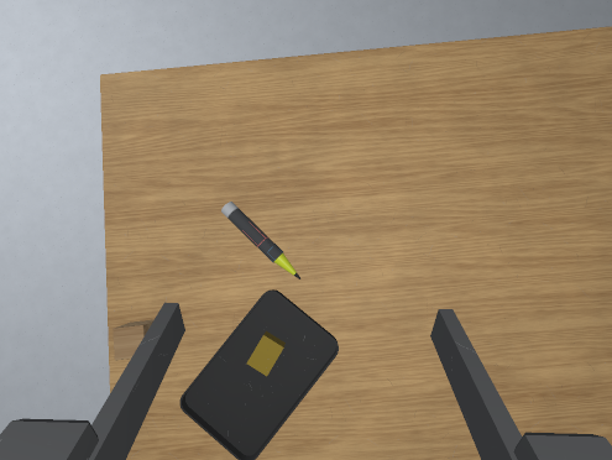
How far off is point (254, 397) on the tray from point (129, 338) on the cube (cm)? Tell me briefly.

16.3 cm

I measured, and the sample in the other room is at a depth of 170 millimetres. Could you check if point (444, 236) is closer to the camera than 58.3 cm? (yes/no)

yes

